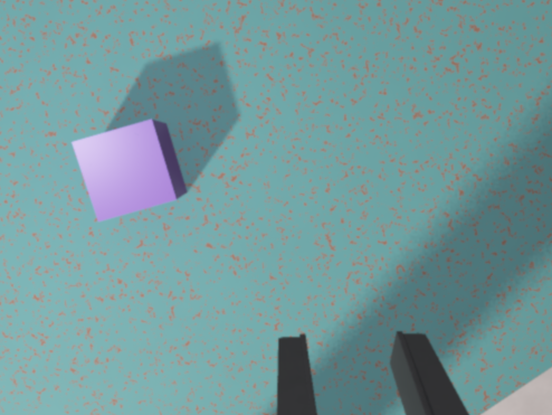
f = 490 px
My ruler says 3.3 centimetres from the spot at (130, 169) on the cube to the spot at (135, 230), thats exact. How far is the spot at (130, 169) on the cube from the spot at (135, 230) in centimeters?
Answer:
3.3 centimetres
